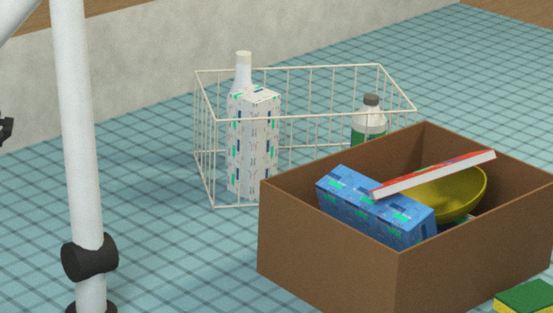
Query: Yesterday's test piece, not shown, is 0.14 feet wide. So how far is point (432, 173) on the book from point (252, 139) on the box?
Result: 1.3 feet.
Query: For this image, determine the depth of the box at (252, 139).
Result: 7 feet.
